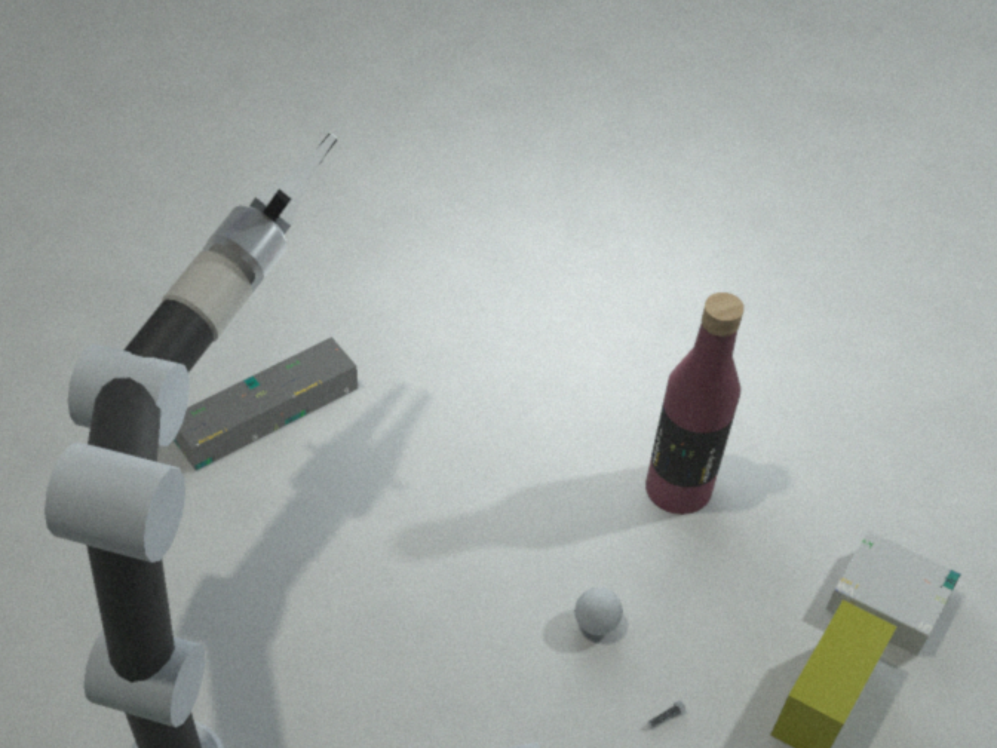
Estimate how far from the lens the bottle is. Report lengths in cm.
About 112.7 cm from the camera.
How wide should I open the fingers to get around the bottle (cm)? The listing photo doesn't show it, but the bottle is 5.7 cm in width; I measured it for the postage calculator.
The stated value is 5.7 cm.
